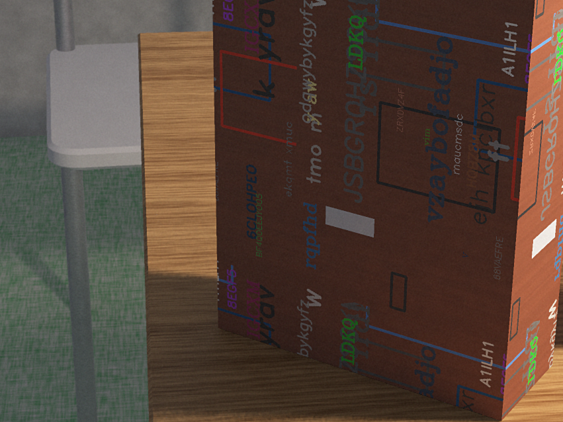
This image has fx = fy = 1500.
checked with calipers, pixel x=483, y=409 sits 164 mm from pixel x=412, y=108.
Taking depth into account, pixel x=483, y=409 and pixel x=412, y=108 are 164 mm apart.
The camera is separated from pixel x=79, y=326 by 2303 mm.
